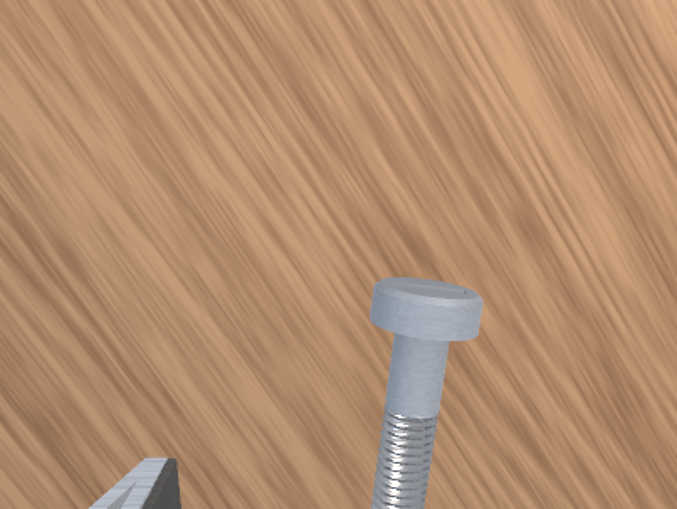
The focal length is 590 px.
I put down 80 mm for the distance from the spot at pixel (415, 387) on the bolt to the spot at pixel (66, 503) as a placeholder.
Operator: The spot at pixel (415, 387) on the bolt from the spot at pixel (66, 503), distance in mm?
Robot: 89 millimetres
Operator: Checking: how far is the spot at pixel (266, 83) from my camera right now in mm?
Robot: 128 millimetres
